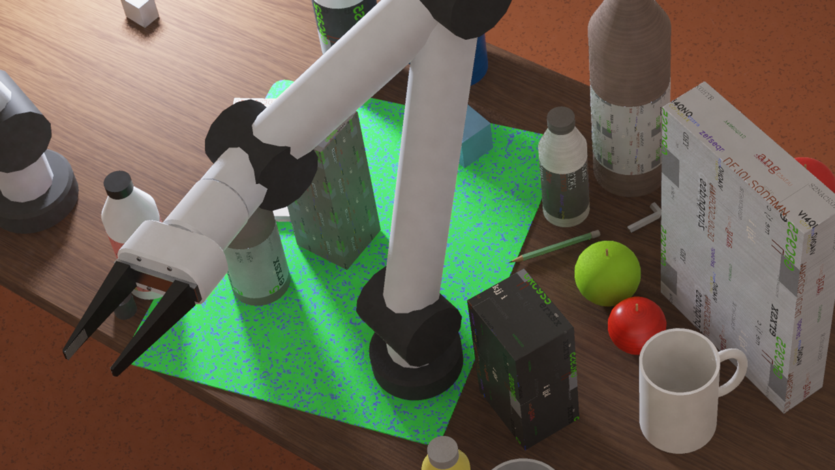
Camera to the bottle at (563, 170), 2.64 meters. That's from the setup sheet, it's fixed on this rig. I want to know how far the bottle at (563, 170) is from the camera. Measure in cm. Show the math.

Distance ~ 264.0 cm (your figure)
Answer: 264.0 cm
